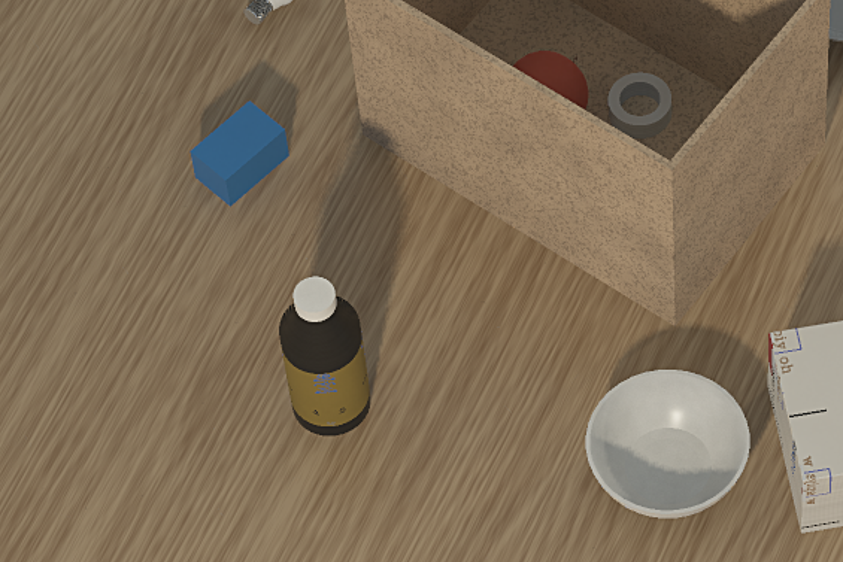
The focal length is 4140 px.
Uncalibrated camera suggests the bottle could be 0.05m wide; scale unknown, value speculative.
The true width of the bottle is 0.06m.
